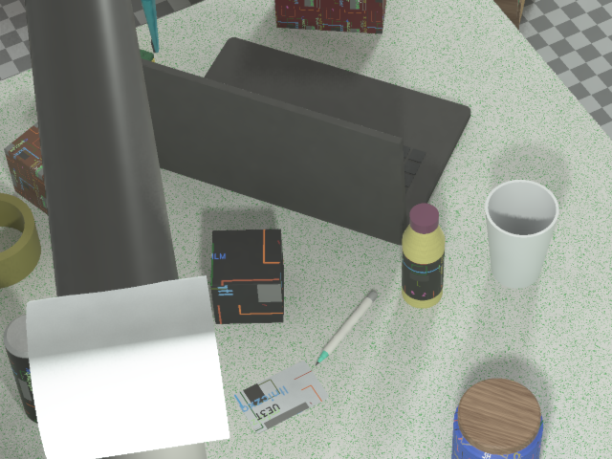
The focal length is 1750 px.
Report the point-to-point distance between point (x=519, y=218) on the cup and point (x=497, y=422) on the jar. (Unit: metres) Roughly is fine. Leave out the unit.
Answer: 0.3
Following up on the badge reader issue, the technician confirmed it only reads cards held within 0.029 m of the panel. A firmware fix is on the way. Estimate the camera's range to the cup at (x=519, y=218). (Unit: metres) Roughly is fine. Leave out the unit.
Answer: 1.9
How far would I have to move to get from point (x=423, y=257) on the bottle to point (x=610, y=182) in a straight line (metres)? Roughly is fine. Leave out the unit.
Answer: 0.3
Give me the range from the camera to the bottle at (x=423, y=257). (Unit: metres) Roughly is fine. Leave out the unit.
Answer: 1.8
